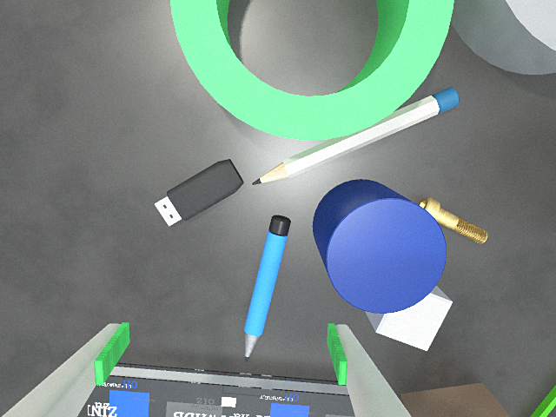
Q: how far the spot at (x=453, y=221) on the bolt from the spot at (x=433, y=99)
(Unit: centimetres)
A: ~6.5 centimeters
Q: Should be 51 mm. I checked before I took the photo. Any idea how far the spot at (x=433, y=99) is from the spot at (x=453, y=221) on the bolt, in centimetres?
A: 5.1 centimeters
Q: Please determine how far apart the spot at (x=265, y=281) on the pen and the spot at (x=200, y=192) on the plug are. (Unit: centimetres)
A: ~4.7 centimeters
